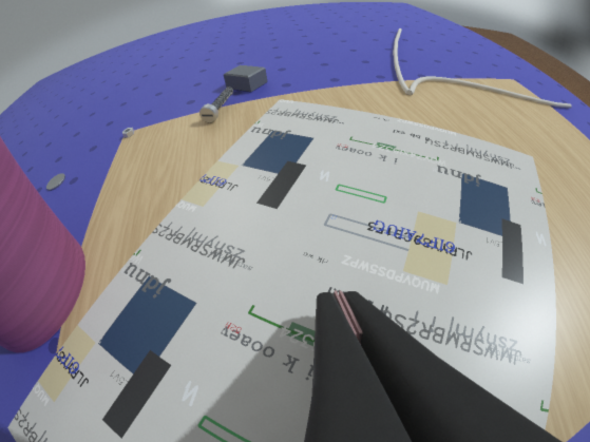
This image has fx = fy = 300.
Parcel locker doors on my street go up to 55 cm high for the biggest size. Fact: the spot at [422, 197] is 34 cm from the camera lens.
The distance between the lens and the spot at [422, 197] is 34 cm.
